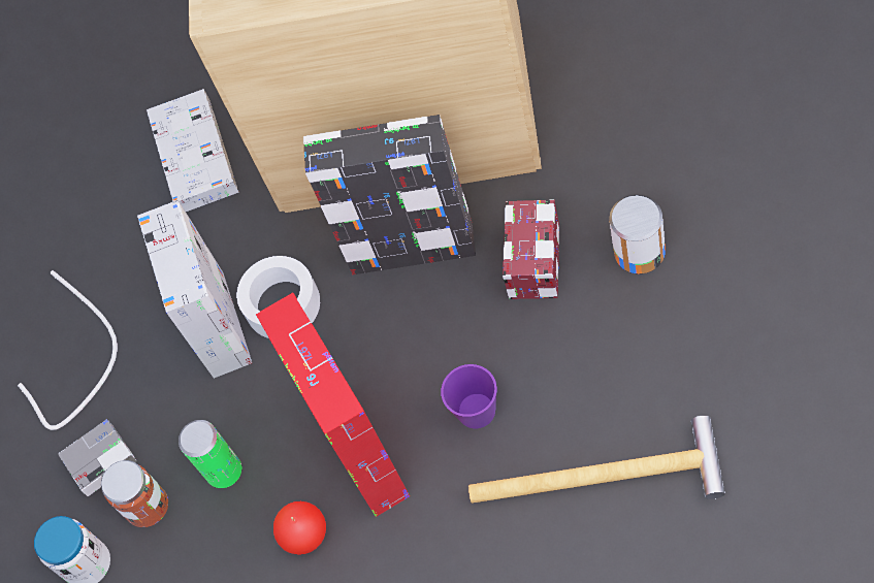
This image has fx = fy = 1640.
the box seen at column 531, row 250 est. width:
0.08 metres
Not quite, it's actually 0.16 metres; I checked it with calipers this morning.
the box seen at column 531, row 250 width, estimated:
0.16 metres
